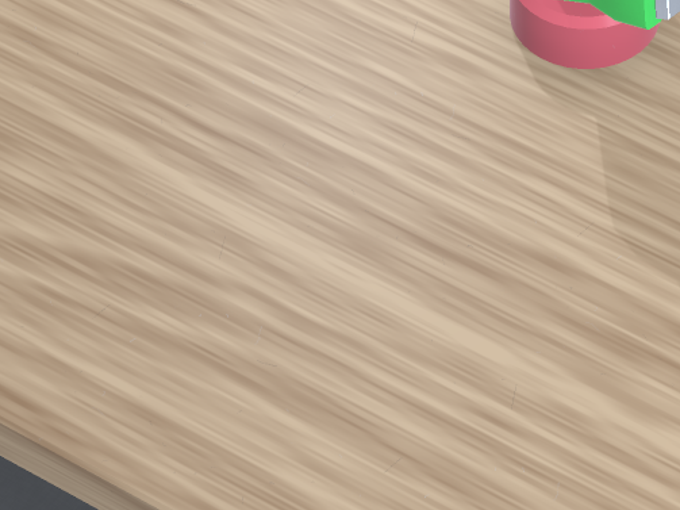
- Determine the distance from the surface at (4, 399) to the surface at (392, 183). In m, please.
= 0.2
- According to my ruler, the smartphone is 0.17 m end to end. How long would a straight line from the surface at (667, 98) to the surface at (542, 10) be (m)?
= 0.07
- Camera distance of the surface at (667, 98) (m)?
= 1.79
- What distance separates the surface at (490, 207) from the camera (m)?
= 1.75
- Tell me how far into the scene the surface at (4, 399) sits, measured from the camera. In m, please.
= 1.69
